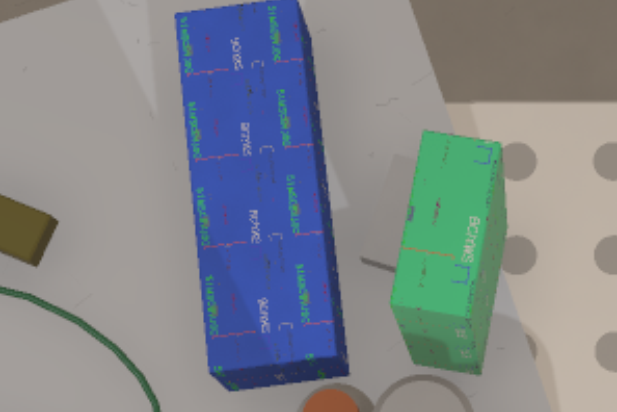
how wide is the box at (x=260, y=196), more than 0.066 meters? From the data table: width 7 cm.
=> yes
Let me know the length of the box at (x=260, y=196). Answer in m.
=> 0.202 meters
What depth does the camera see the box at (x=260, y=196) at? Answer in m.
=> 0.939 meters
